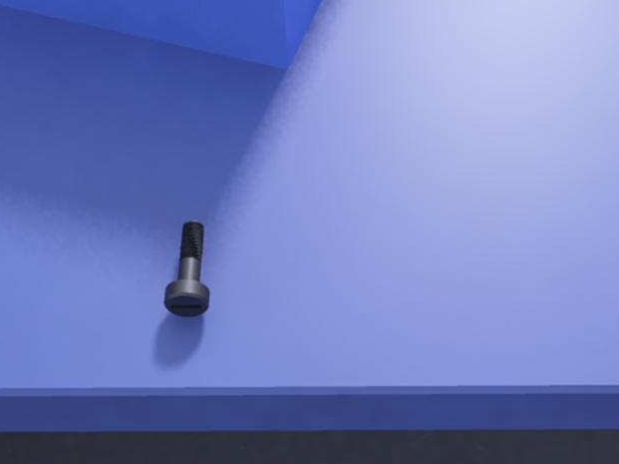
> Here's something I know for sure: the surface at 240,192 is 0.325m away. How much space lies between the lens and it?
0.325m.
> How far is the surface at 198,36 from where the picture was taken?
Roughly 0.358m.
